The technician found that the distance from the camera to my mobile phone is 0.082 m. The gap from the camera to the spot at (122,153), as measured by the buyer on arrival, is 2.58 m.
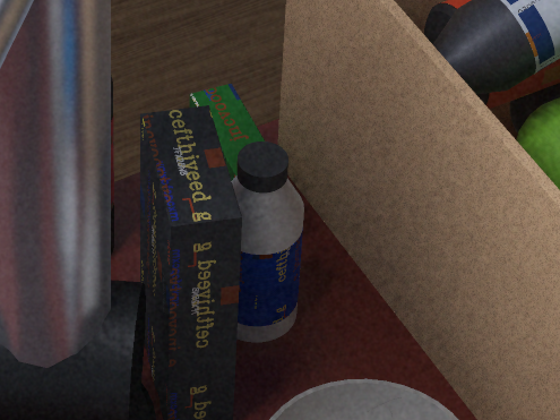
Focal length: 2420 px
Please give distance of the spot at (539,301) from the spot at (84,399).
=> Approximately 0.26 m
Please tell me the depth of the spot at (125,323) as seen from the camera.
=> Approximately 1.32 m
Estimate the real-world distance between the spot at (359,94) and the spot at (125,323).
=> Approximately 0.23 m
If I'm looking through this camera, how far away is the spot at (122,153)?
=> 2.58 m
